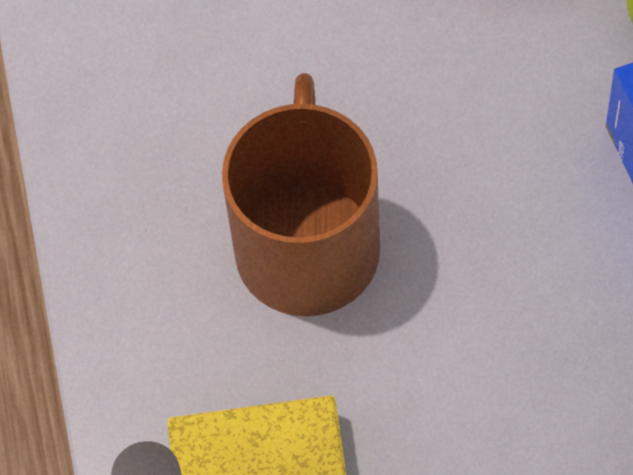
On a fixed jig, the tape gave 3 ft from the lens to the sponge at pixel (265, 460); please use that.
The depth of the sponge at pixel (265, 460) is 3 ft.
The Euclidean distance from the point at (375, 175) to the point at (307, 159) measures 0.2 ft.
